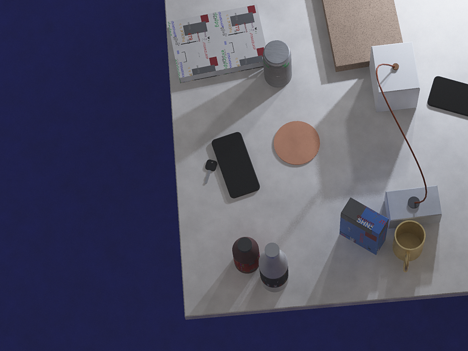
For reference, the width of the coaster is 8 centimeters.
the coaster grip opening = 8 centimeters
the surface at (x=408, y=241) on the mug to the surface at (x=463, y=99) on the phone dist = 28 centimeters
